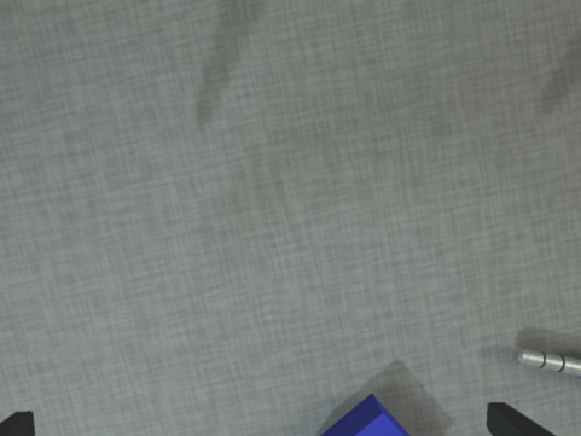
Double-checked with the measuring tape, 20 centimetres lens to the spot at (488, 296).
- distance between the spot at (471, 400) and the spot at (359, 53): 13.7 centimetres
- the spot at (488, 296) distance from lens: 20 centimetres
